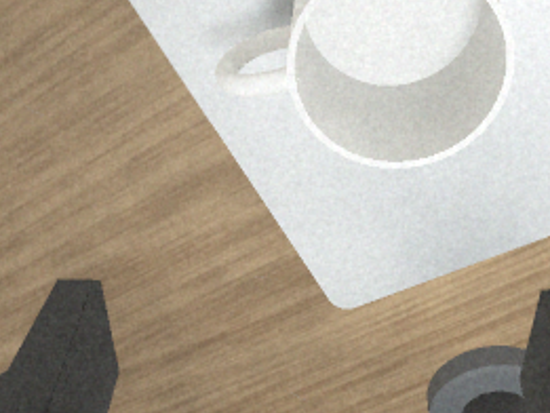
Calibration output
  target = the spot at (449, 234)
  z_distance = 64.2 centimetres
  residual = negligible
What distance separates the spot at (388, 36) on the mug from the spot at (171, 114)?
16.5 centimetres.
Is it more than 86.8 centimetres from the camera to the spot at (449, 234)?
No.
